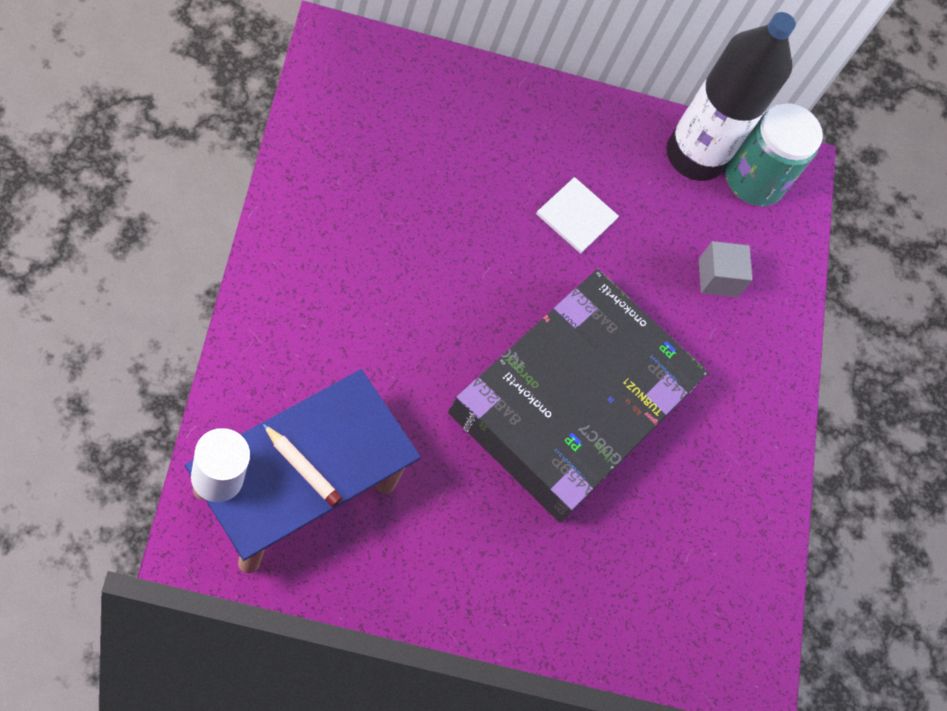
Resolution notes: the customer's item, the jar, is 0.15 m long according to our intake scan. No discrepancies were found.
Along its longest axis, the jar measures 0.15 m.
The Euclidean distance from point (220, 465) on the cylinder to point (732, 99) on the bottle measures 0.81 m.
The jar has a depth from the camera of 2 m.
